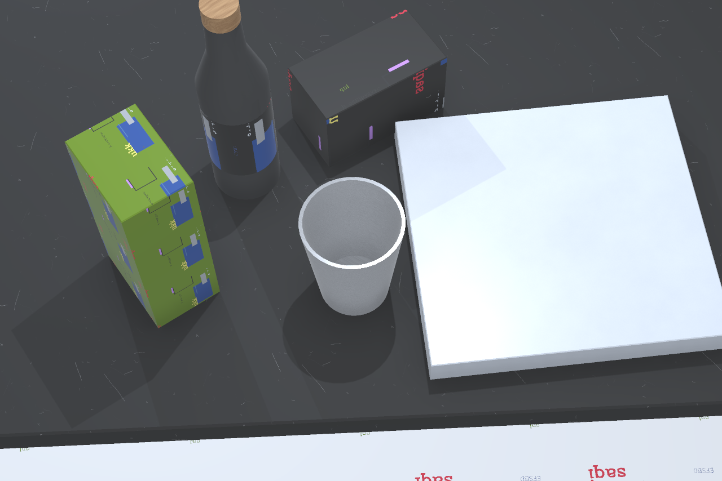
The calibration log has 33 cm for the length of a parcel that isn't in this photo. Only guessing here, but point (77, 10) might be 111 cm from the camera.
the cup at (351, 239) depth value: 108 cm
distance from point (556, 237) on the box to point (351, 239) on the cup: 17 cm
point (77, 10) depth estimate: 124 cm
